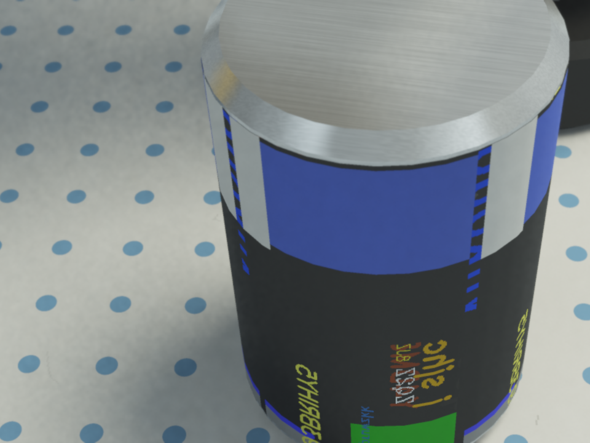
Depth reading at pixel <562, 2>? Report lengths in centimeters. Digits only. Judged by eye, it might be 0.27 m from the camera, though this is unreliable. 35.3
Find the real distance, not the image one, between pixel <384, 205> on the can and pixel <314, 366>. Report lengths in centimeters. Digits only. 5.7
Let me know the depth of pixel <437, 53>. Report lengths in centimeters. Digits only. 21.7
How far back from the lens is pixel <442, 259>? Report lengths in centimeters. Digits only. 22.3
